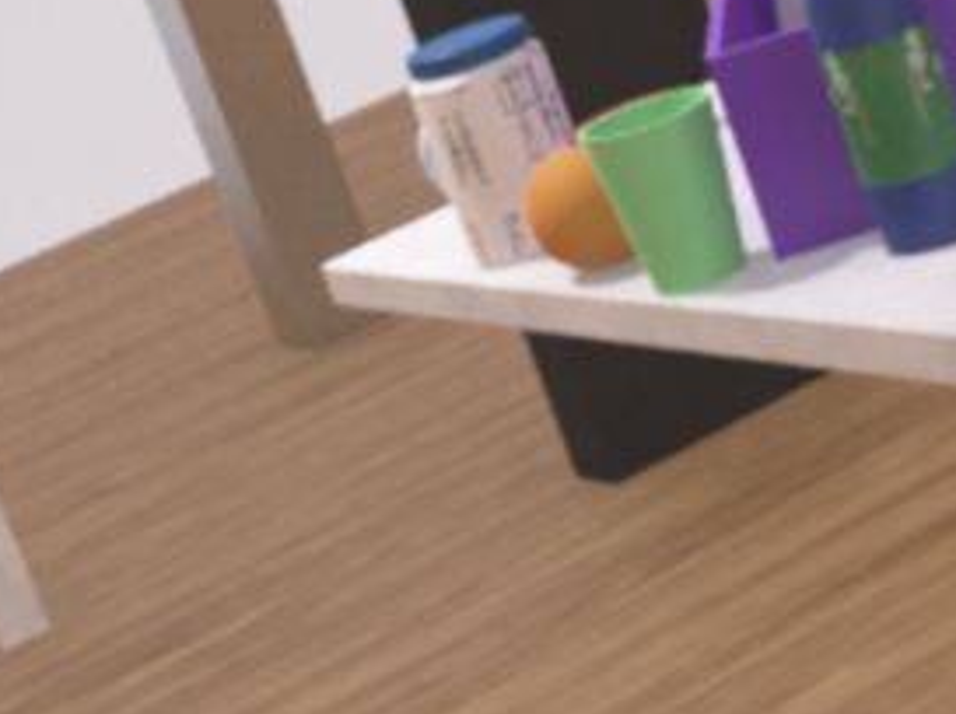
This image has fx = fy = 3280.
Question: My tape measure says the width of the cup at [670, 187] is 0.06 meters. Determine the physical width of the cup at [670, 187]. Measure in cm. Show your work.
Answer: Physical size = 6.0 cm (given)
There's nothing to calculate: the width is 6.0 cm.
